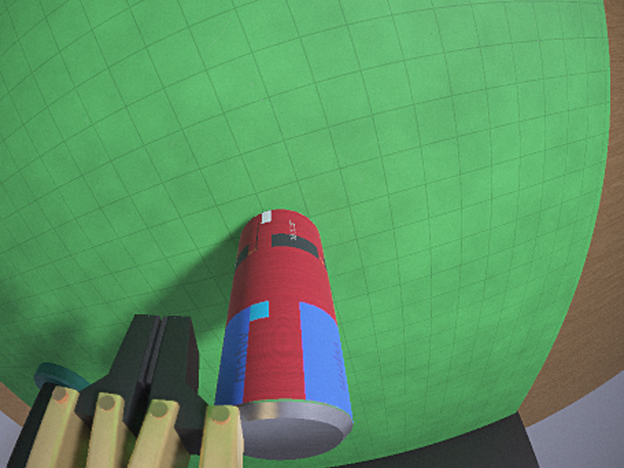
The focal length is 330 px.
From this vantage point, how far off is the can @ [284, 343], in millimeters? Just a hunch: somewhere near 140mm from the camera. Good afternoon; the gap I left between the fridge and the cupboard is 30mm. 112mm
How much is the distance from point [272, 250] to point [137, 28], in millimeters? 142mm
